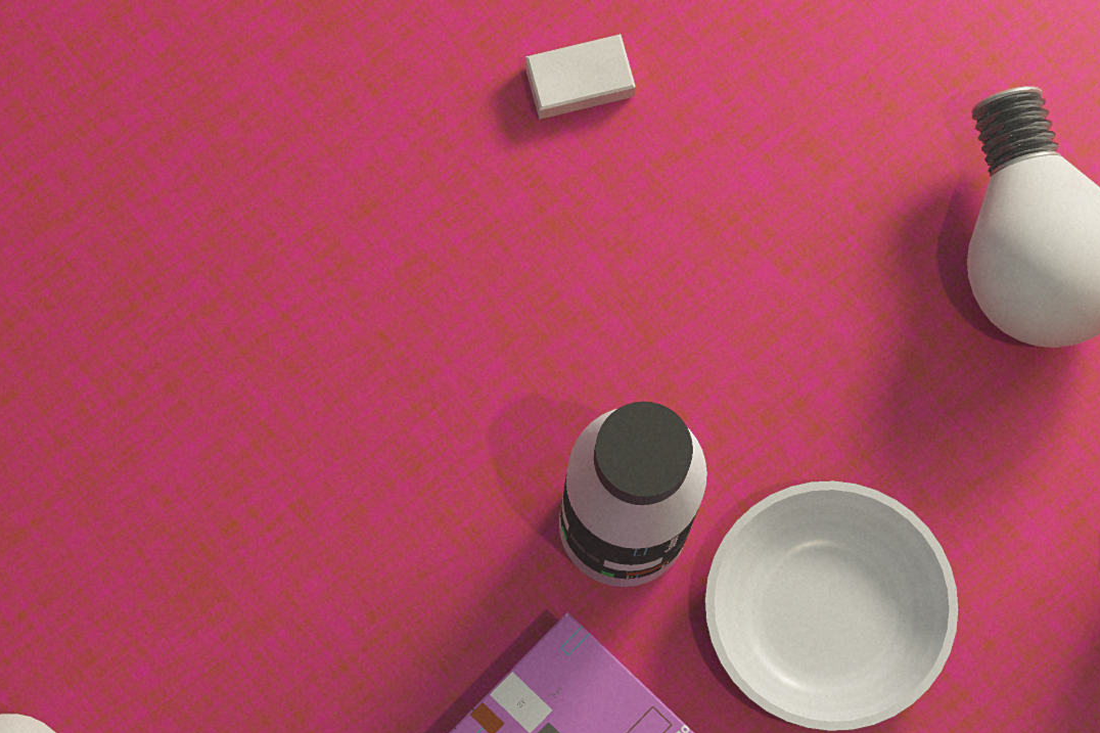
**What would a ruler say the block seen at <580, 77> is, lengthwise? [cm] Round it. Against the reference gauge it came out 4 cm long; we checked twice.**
It's 4 cm.

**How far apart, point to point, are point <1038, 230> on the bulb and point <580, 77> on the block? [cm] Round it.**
Straight line: 19 cm.

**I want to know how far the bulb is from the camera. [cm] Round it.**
The camera is 114 cm from the bulb.

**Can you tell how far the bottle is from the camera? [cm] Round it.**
The depth is 105 cm.

